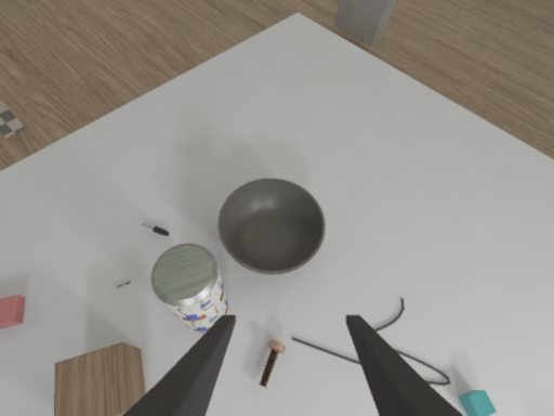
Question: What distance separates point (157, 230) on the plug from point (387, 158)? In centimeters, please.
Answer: around 35.9 centimeters

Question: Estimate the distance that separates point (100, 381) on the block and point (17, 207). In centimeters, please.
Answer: around 28.2 centimeters

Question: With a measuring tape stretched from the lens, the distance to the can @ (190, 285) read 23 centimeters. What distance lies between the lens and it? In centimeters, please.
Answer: 23 centimeters

